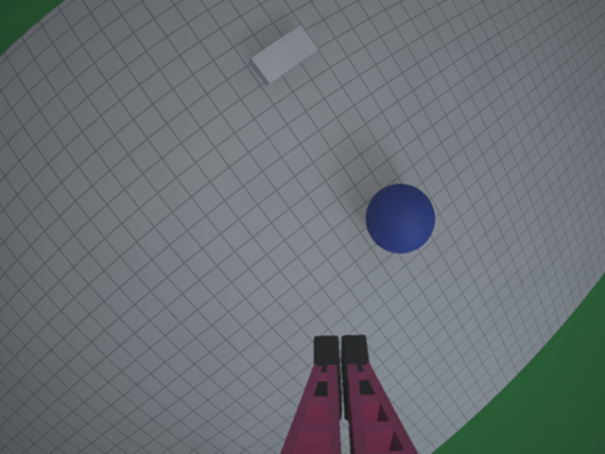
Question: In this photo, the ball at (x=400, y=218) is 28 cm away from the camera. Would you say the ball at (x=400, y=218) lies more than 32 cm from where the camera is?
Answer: nope

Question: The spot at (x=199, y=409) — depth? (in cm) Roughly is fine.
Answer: 33 cm

